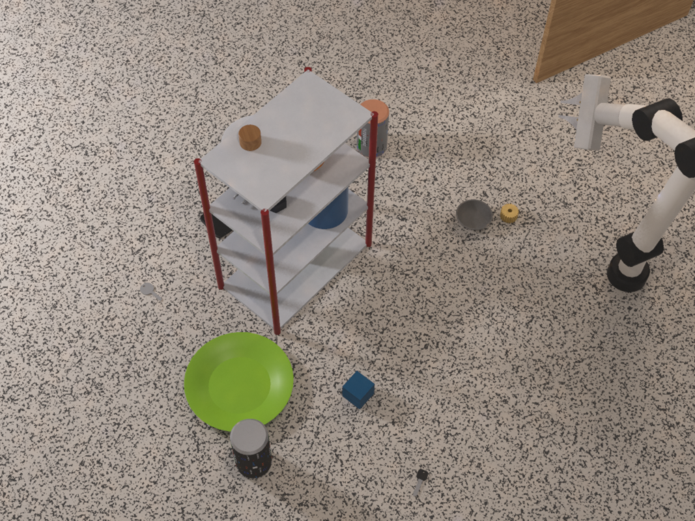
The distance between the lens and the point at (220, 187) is 2.2 meters.
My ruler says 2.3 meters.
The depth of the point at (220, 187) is 2.3 meters.
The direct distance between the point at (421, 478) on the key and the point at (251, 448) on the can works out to 0.33 meters.
